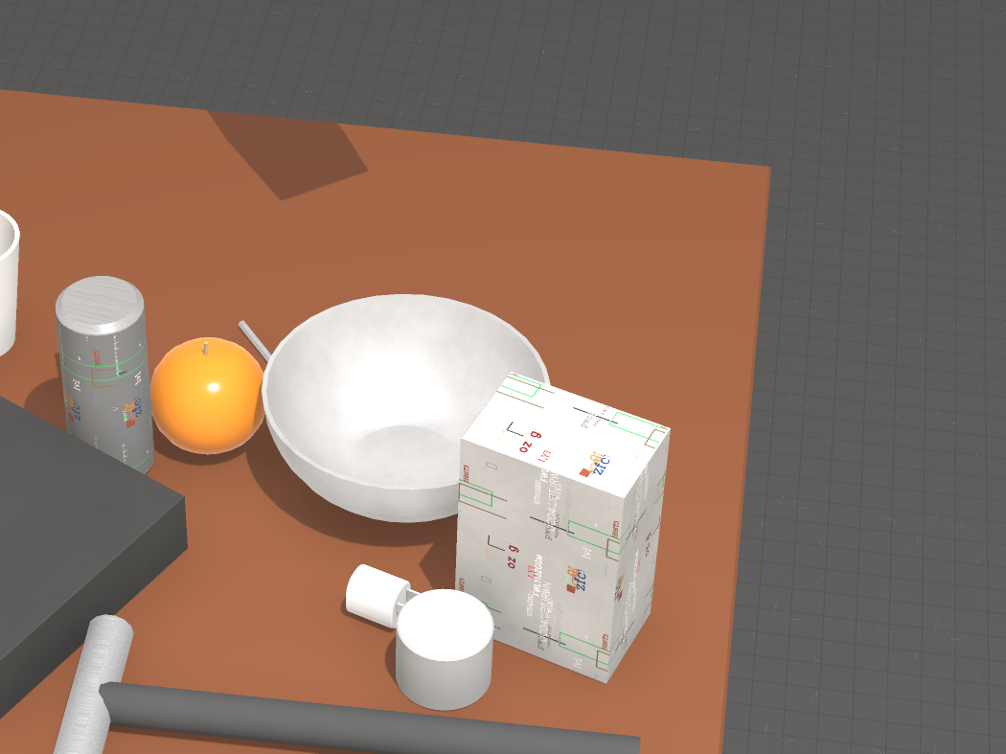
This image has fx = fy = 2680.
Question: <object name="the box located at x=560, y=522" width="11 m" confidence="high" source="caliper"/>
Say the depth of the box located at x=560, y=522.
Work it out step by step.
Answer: 11 m can't be right, so I'll go by the picture.
Actual span ≈ 11.5 cm
Edge pixels: (458, 516), (657, 538)
Span in the image = √((657 − 458)² + (538 − 516)²) = 200 px
Distance from the camera = focal length × actual span ÷ span in the image = 2680 × 11.5 ÷ 200 = 154.1 cm
